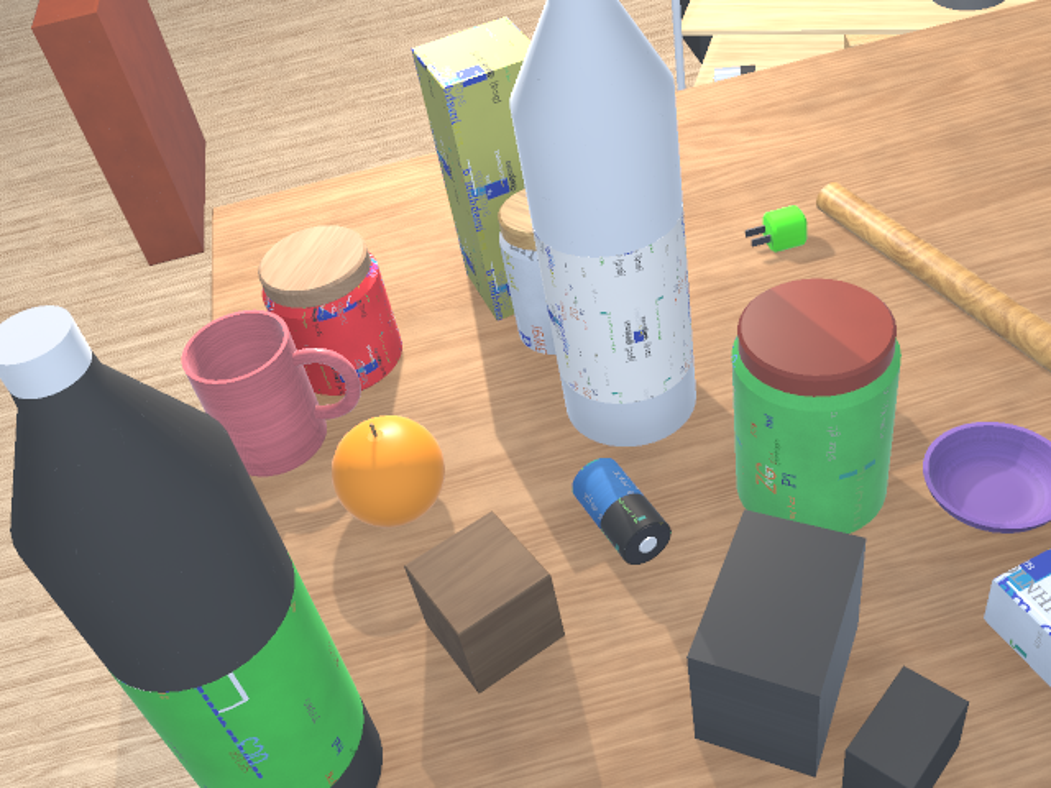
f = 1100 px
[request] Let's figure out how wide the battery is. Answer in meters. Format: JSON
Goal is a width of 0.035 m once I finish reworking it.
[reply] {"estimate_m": 0.031}
